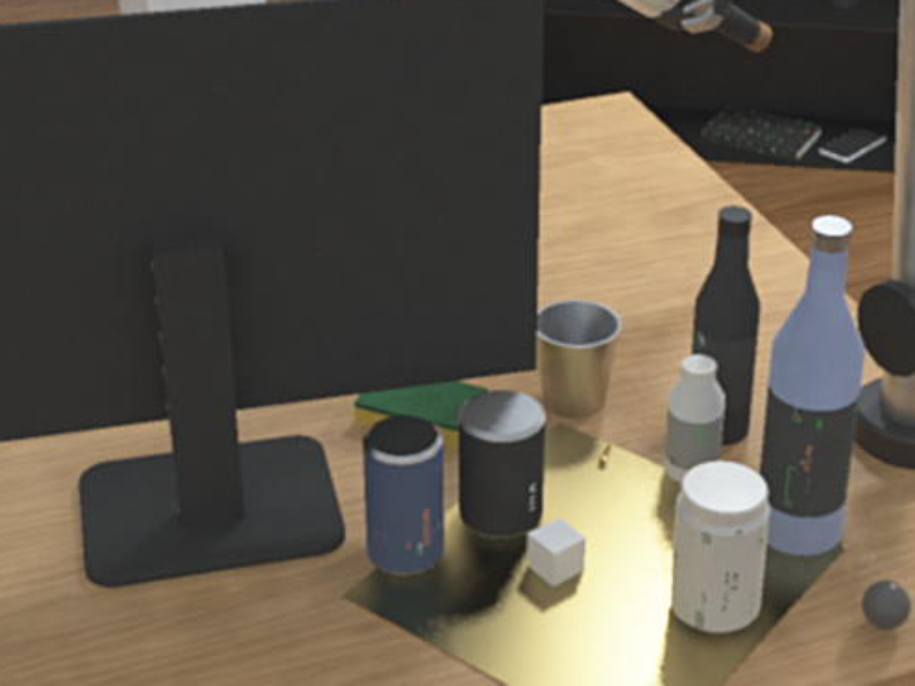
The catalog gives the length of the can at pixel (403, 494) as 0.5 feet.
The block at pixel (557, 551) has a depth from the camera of 5.5 feet.
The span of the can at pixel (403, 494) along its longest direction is 0.5 feet.
